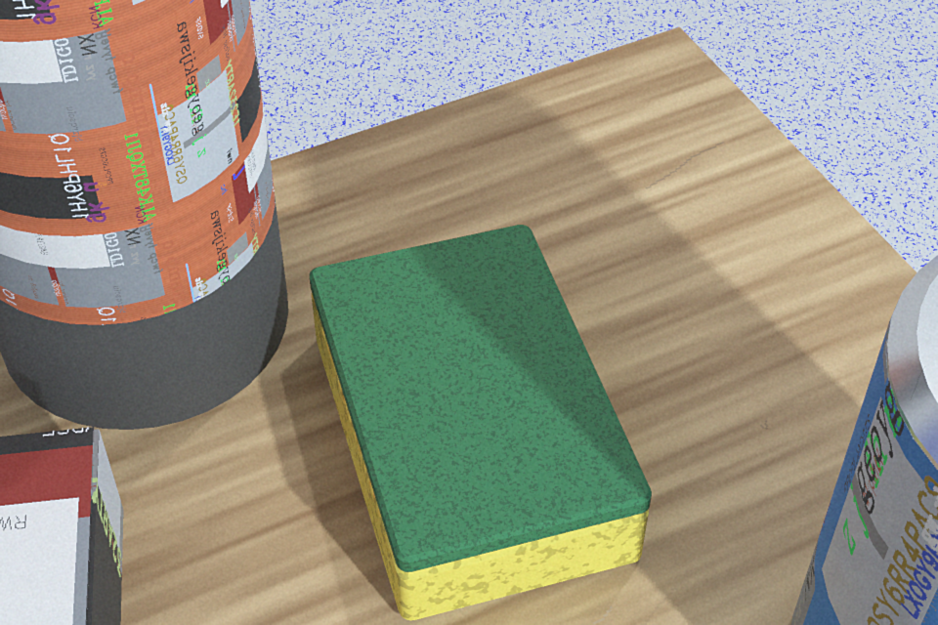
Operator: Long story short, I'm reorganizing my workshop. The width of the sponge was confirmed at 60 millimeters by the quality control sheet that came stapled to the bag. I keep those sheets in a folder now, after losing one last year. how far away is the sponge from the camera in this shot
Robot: 336 millimeters.
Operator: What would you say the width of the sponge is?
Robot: 60 millimeters
